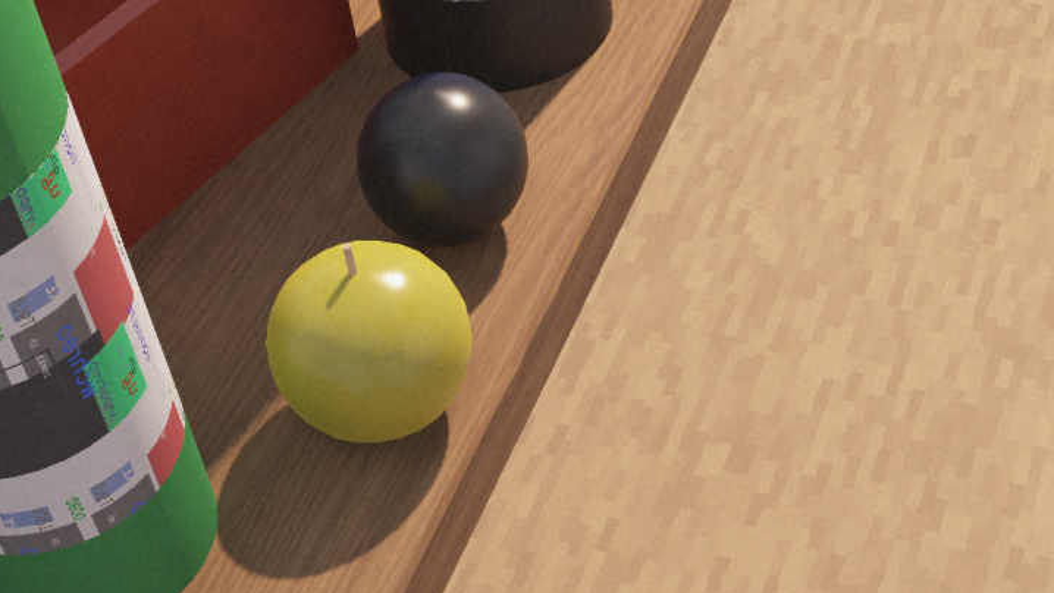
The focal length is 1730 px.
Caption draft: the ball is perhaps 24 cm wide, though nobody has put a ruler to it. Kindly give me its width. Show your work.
Distance from the camera ≈ 55.6 cm
Opposite edges: (357, 160), (527, 160)
Size in pixels = 527 − 357 = 170 px
Real size = distance from the camera × size in pixels ÷ focal length = 55.6 × 170 ÷ 1730 = 5.5 cm
